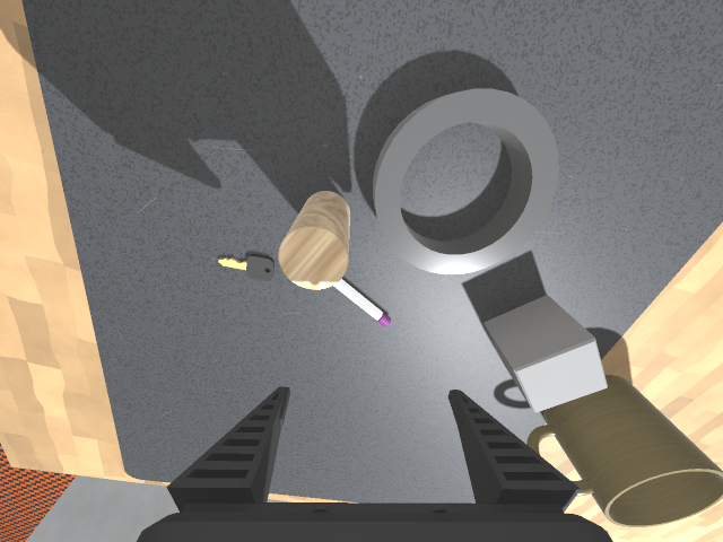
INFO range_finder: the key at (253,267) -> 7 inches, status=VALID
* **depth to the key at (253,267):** 7 inches
